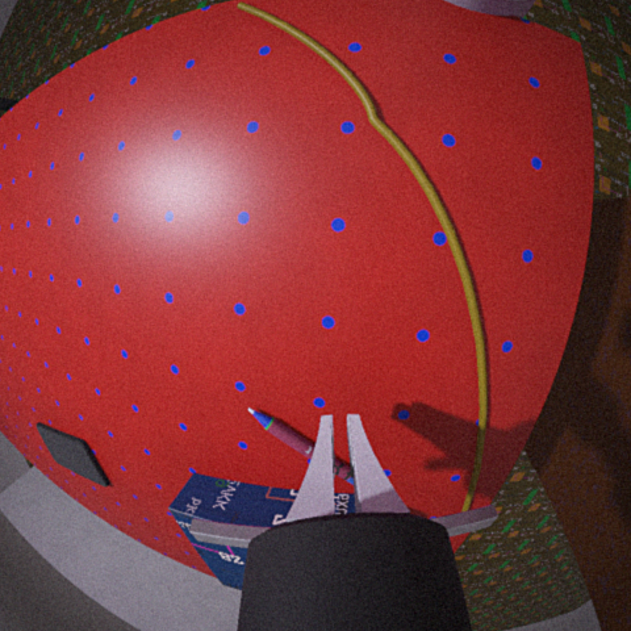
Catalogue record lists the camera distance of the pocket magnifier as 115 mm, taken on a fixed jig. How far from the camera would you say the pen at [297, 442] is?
171 mm.
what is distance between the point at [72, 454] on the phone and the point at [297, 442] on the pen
316 mm.
